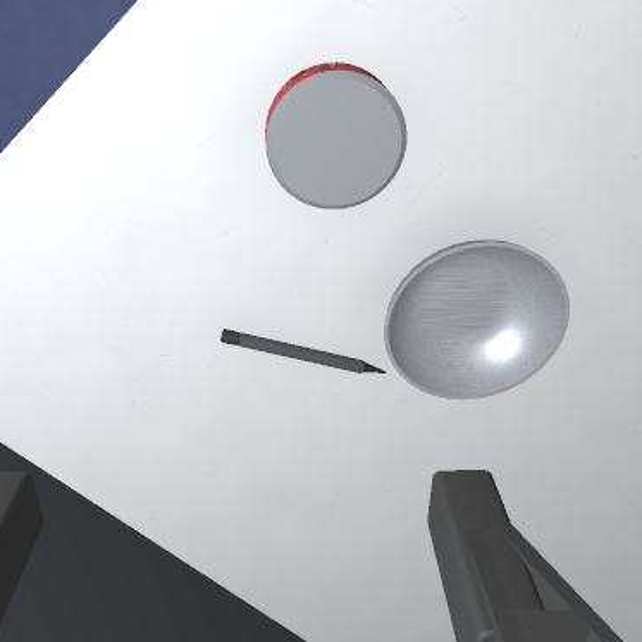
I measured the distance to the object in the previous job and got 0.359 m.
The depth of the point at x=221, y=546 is 0.598 m.
